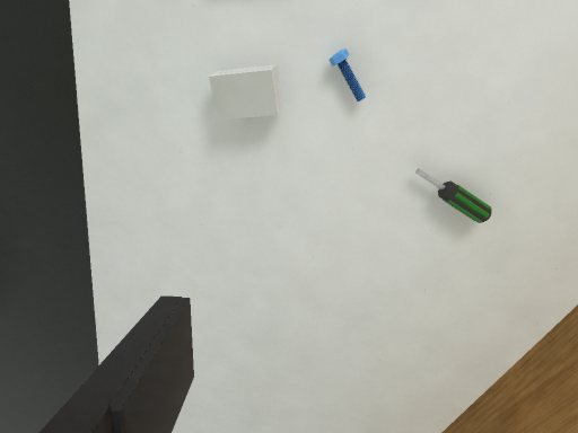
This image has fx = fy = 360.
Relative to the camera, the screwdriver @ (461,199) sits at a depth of 37.1 centimetres.
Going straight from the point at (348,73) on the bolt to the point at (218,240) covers 26.7 centimetres.
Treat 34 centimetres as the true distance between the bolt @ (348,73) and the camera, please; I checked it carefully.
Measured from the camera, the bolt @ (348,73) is 34 centimetres away.
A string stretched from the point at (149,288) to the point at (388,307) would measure 36.5 centimetres.
